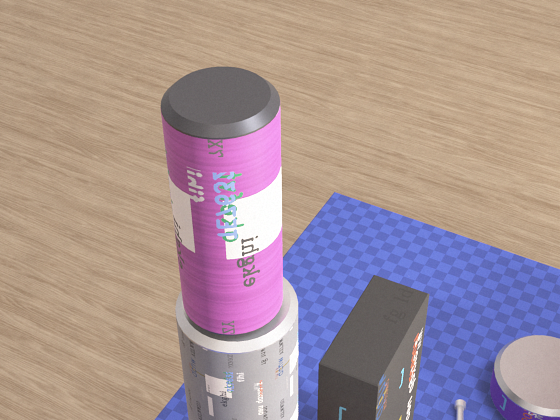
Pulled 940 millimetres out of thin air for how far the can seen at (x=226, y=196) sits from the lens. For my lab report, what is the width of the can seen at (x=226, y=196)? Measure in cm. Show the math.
Depth ≈ 44.7 cm
Endpoints: (171, 201), (281, 200)
Size in the image = √((281 − 171)² + (201 − 200)²) = 110 px
Focal length ≈ 950 px
Real size = depth × size in the image / focal length = 44.7 × 110 / 950 = 5.2 cm
